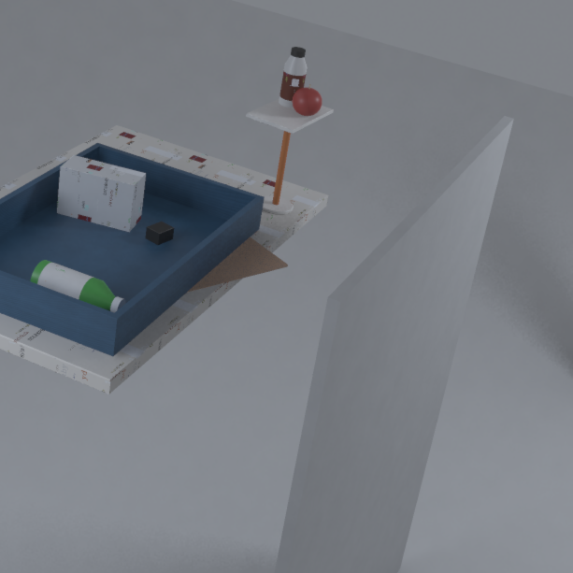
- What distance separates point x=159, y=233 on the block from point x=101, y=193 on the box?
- ~0.14 meters
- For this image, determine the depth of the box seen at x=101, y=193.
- ~2.47 meters
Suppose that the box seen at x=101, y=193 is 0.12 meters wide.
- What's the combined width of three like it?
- 0.36 meters
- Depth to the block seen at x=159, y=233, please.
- ~2.44 meters
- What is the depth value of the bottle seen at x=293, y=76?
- ~2.58 meters
